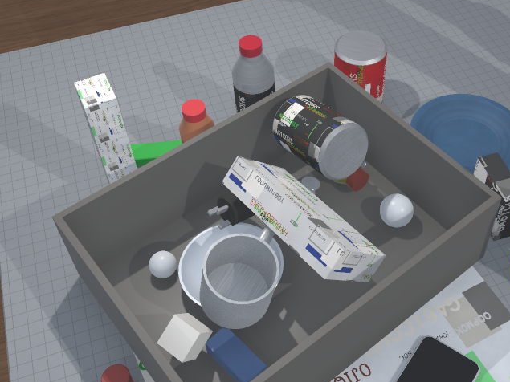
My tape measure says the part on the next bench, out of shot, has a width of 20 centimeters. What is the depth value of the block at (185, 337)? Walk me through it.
True size: about 4.5 cm
Edges: (167, 326), (202, 348)
Apparent size = sqrt((202 - 167)^2 + (348 - 326)^2) = 41 px
Focal length: about 710 px
Depth = focal length * true size / apparent size = 710 * 4.5 / 41 = 77.9 cm
